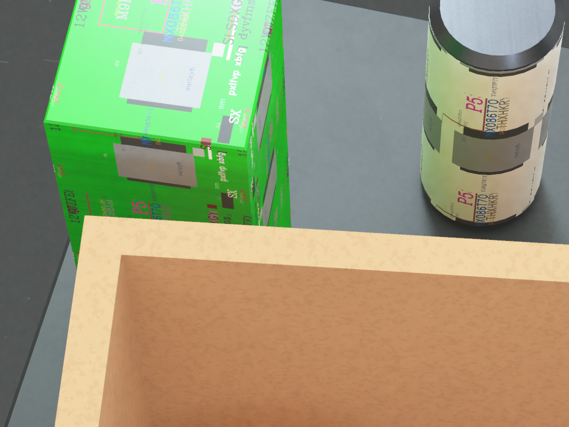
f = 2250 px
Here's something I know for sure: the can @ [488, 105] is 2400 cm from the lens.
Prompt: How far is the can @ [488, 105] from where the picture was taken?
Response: Roughly 89 cm. The 2400 cm figure must have the wrong number or unit.

